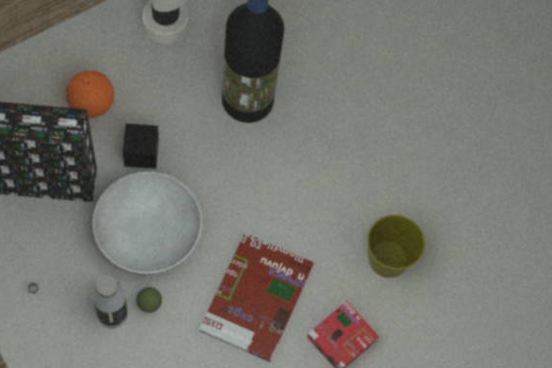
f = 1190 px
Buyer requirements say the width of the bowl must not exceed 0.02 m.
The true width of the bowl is 0.17 m.
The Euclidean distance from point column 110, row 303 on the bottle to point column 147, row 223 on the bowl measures 0.2 m.
